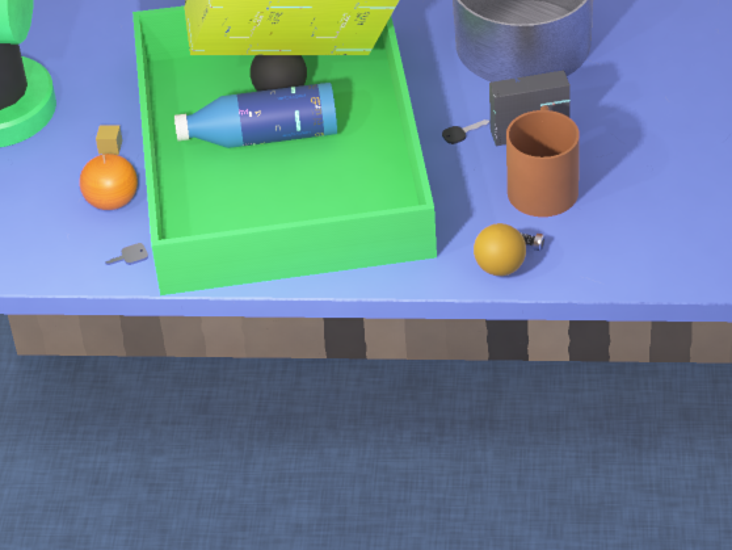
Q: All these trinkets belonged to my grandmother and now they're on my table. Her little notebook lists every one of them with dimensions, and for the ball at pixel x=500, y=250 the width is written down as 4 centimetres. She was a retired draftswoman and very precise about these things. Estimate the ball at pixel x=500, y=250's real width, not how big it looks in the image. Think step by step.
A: Physical size = 4.0 cm (given)
Answer: 4.0 cm
